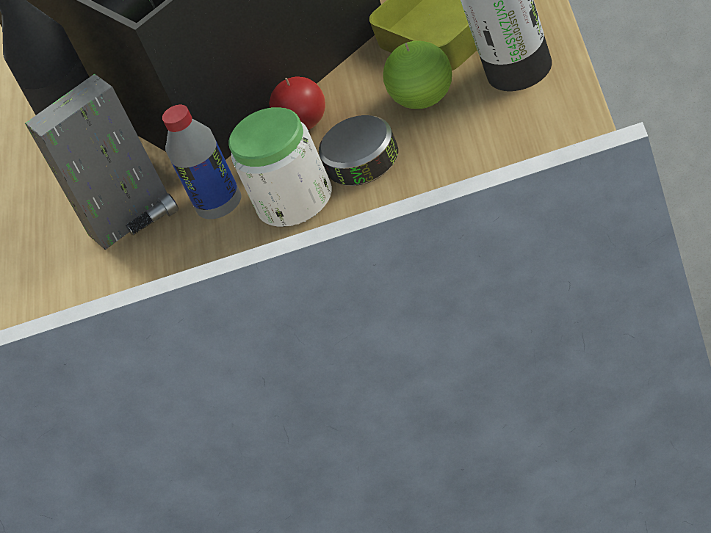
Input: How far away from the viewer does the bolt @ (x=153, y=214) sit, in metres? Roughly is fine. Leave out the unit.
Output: 2.1
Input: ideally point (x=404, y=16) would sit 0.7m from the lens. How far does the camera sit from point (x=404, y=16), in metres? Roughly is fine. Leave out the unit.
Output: 2.3
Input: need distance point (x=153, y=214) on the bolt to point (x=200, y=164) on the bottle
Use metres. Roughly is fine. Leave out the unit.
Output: 0.1
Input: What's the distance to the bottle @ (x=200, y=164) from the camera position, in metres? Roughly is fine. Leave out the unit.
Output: 2.1
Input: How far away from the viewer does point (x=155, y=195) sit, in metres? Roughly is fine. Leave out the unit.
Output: 2.2
